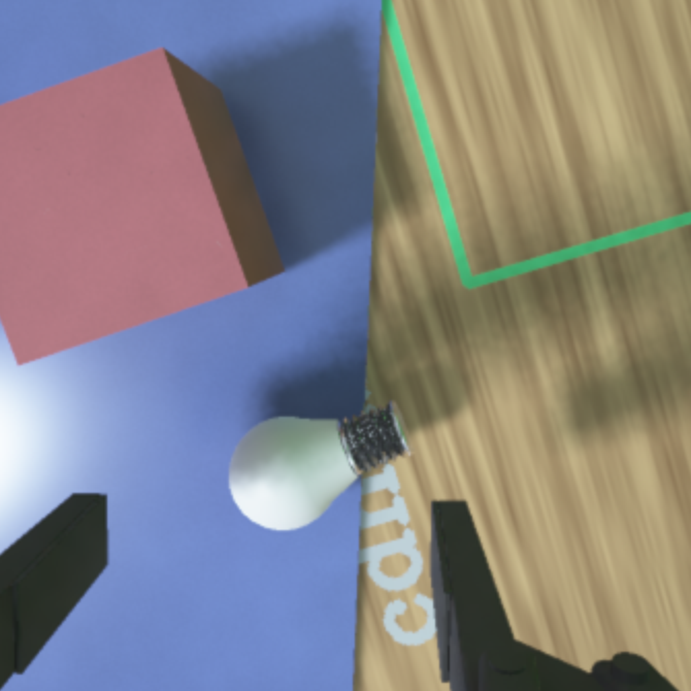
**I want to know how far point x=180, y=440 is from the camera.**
203 millimetres

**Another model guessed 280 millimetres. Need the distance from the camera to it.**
203 millimetres

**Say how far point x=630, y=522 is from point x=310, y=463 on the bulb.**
86 millimetres

